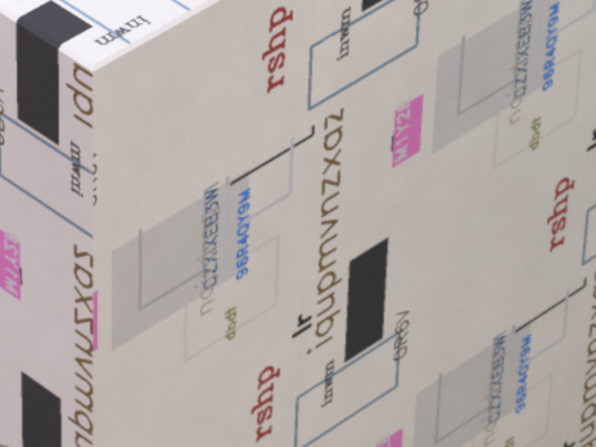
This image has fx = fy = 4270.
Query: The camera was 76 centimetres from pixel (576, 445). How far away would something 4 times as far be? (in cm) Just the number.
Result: 304
